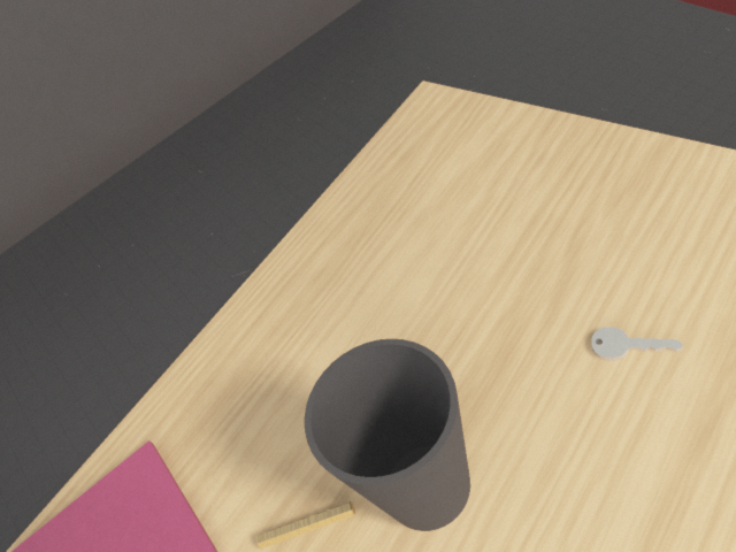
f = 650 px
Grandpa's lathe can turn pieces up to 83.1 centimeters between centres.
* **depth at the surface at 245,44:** 71.7 centimeters
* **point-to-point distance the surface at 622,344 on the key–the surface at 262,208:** 28.5 centimeters
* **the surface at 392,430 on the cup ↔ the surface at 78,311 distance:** 28.4 centimeters
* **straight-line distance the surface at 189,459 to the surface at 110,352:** 11.5 centimeters
